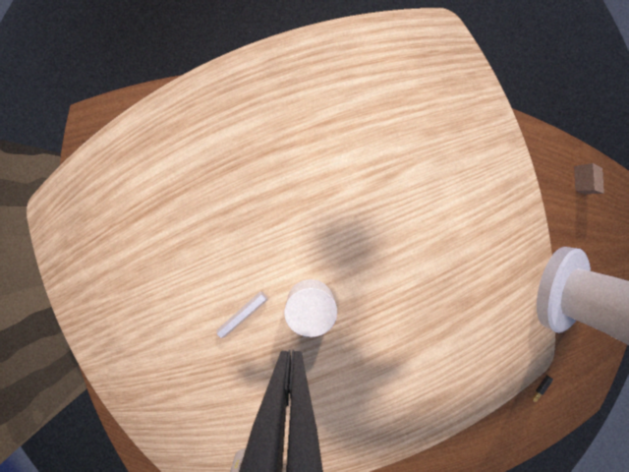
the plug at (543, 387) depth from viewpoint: 188 mm
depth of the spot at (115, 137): 162 mm
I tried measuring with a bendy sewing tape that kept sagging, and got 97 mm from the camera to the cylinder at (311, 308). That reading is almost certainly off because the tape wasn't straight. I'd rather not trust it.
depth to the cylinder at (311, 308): 153 mm
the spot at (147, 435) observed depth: 184 mm
